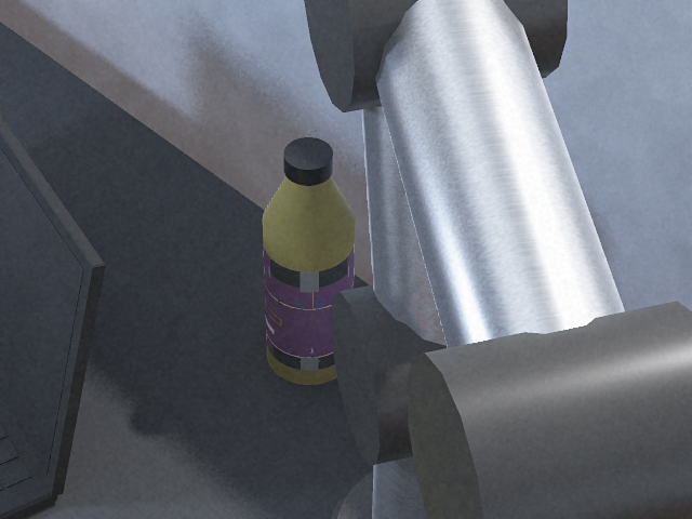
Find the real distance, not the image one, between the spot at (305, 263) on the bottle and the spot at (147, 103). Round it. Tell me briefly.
From the spot at (305, 263) on the bottle to the spot at (147, 103) it is 46 cm.
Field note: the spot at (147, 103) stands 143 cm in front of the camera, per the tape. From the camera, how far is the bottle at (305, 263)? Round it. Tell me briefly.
Measured from the camera, the bottle at (305, 263) is 102 cm away.
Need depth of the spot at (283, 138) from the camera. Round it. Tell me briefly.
Relative to the camera, the spot at (283, 138) sits at a depth of 130 cm.
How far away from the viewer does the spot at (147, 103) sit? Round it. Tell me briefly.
The spot at (147, 103) has a depth from the camera of 143 cm.
